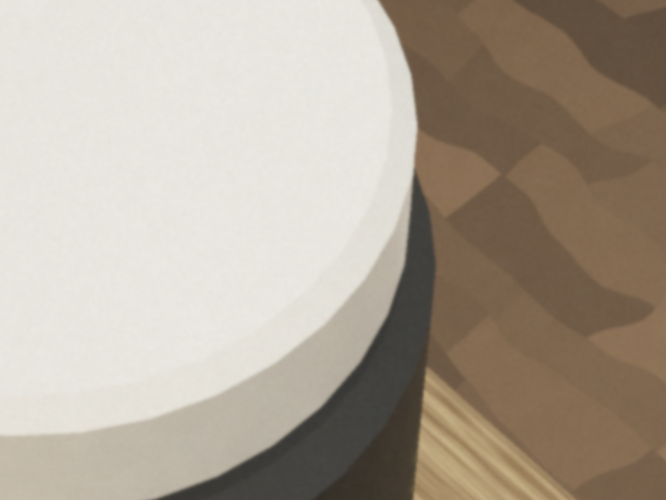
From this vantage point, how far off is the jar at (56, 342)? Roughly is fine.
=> Close to 8 inches.
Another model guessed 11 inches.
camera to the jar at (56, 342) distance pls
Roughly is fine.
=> About 8 inches from the camera.
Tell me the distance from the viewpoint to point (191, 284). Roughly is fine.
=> 8 inches from the camera.
